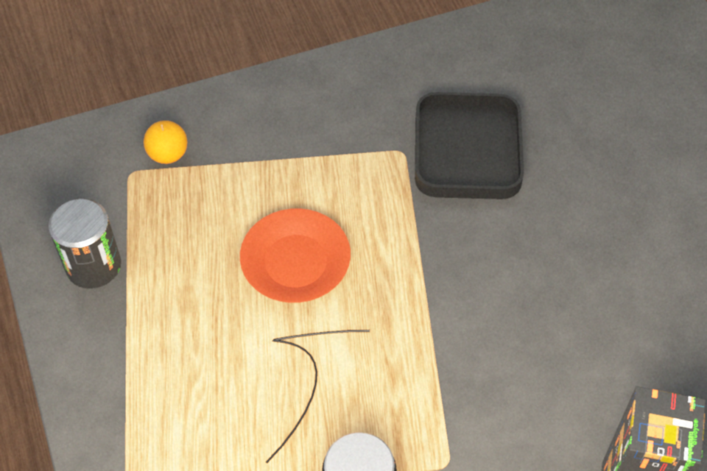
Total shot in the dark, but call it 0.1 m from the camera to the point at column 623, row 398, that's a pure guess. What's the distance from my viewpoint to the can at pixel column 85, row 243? 1.5 m from the camera.
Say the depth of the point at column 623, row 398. I'd say 1.51 m.
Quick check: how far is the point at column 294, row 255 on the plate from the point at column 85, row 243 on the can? Estimated: 0.28 m.
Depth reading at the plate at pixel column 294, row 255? I'd estimate 1.61 m.
